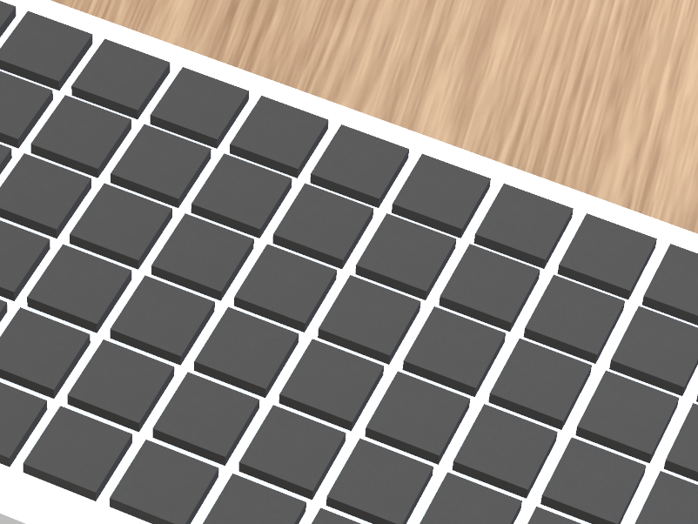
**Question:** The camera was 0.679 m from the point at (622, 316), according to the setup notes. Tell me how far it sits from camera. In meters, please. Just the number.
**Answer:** 0.679

